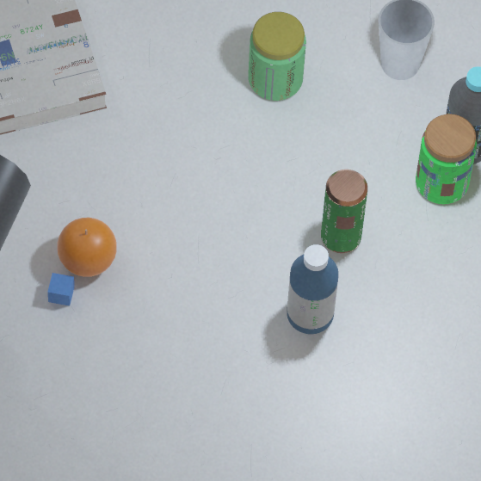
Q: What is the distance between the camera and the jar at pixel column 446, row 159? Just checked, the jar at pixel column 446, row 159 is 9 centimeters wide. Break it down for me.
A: Physical size ≈ 9.0 cm (from the question)
Opposite edges: (419, 153), (473, 164)
Apparent size = √((473 − 419)² + (164 − 153)²) = 55 px
Focal length ≈ 2860 px
Distance from the camera = focal length × physical size ÷ apparent size = 2860 × 9.0 ÷ 55 = 468.0 cm
